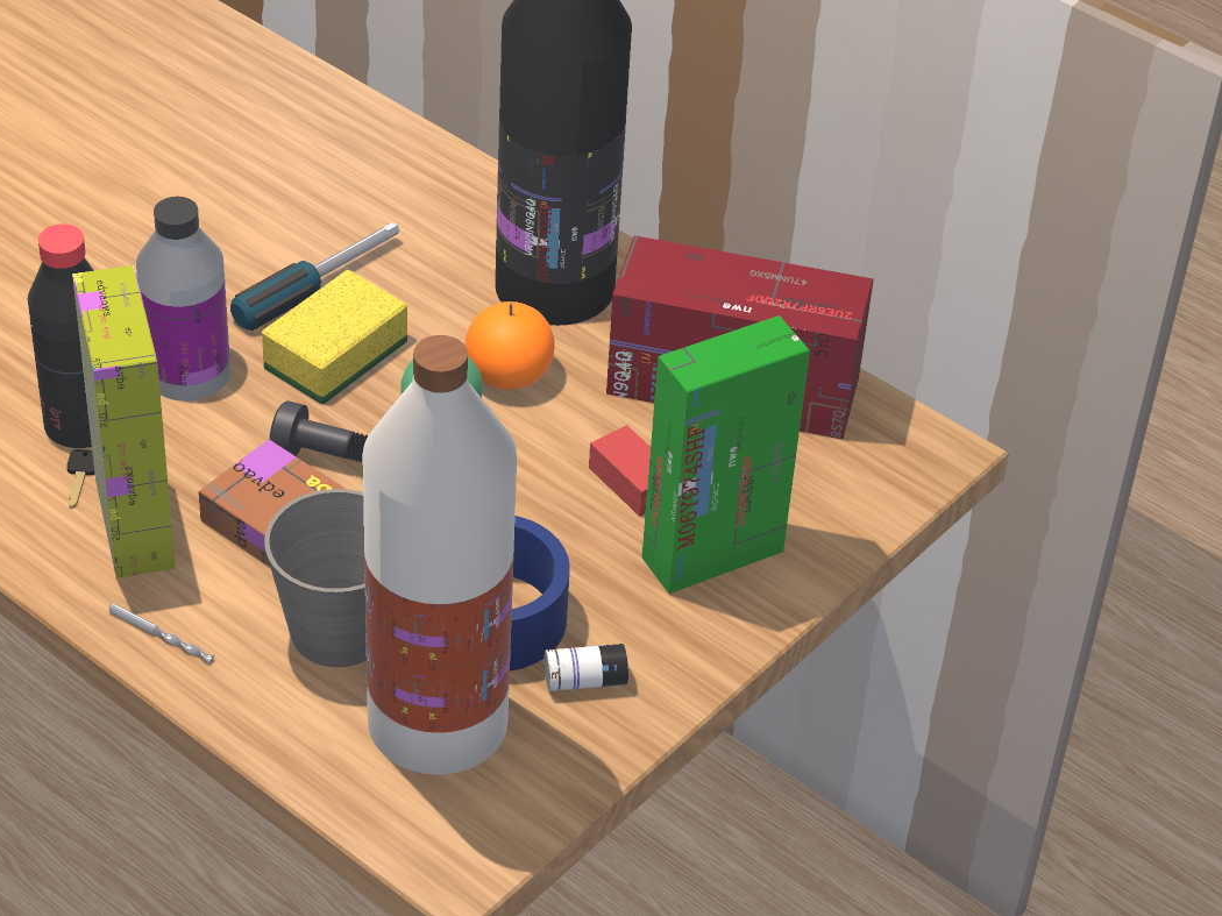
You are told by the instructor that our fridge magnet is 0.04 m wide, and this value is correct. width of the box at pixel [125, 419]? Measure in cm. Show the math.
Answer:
Depth ≈ 175.9 cm
Endpoints: (90, 425), (161, 417)
Span in the image = sqrt((161 - 90)^2 + (425 - 417)^2) = 71 px
Focal length ≈ 2820 px
Actual span = depth * span in the image / focal length = 175.9 * 71 / 2820 = 4.4 cm
